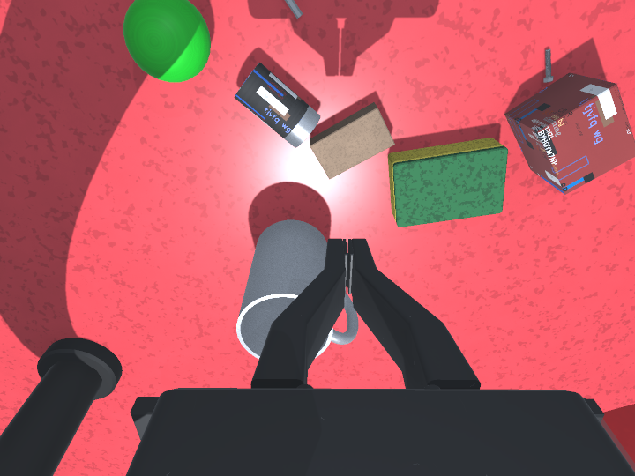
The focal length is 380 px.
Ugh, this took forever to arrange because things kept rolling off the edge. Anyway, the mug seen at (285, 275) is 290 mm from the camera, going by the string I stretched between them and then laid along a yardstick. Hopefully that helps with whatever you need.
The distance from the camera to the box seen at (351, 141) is 308 mm.
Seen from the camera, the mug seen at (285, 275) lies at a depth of 290 mm.
